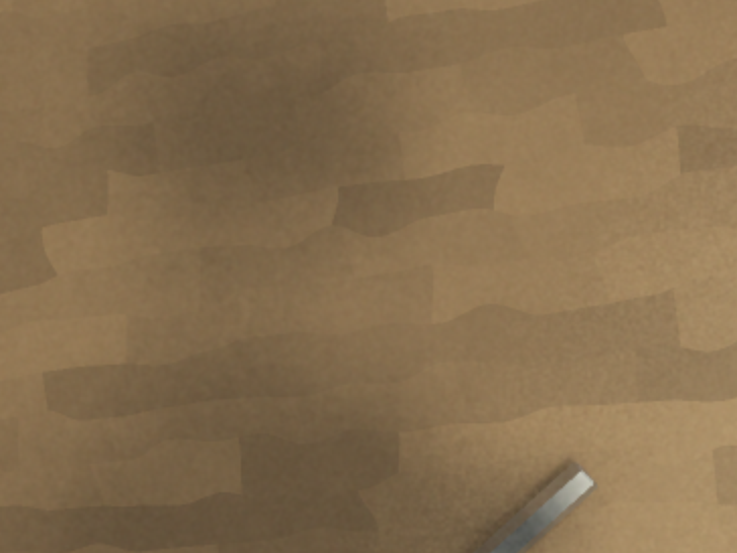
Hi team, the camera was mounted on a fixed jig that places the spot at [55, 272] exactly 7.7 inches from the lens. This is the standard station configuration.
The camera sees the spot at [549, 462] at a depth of 6.4 inches.
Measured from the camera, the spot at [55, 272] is 7.7 inches away.
